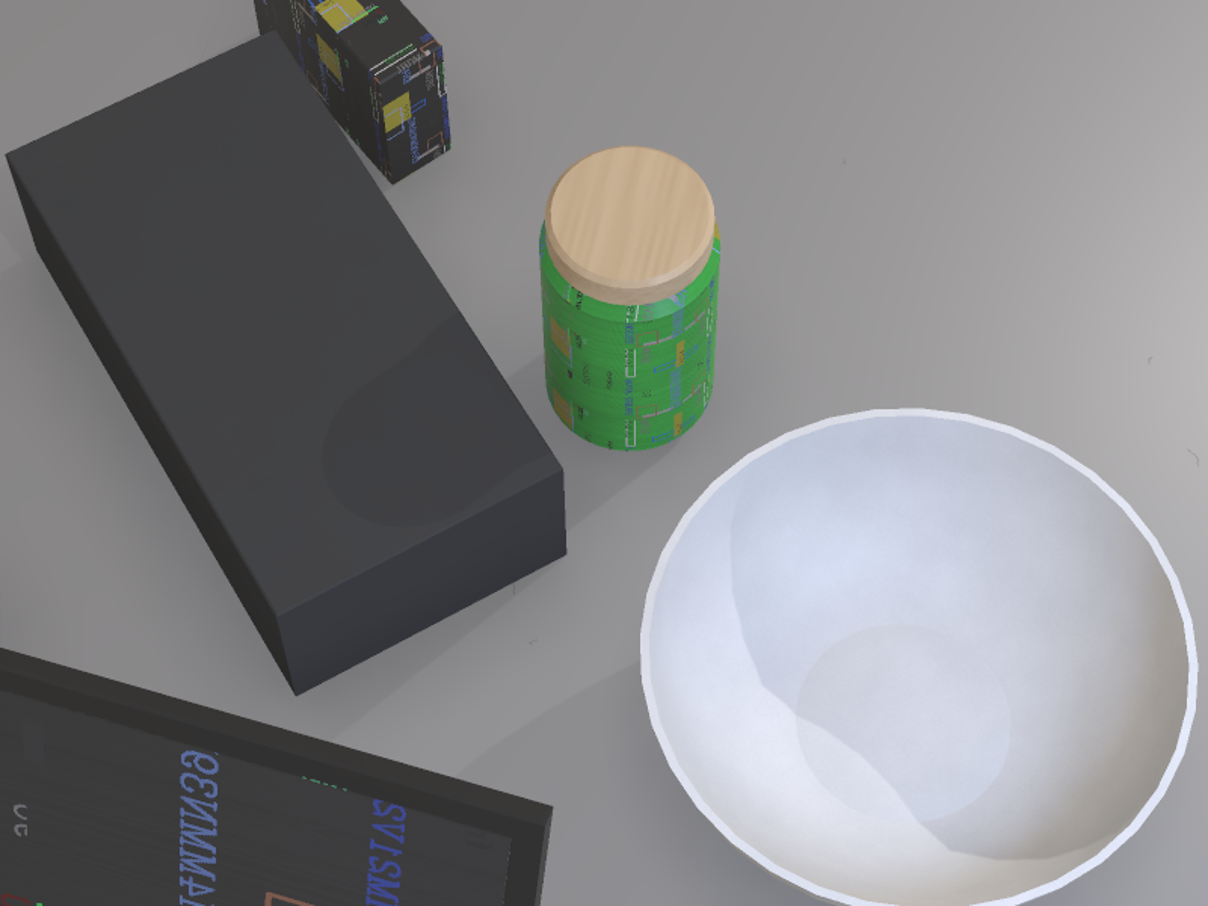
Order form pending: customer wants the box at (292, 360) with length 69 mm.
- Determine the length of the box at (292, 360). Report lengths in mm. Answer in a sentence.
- My estimate is 228 mm.
